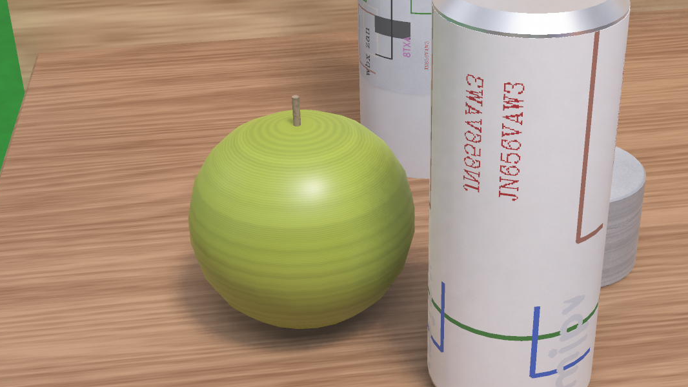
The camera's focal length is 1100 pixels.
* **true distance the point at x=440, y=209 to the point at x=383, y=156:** 5.4 centimeters
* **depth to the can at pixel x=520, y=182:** 29.4 centimeters
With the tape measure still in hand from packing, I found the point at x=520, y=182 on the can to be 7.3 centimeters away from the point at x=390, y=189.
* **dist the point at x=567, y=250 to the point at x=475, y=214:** 2.9 centimeters
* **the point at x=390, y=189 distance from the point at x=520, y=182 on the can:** 7.3 centimeters
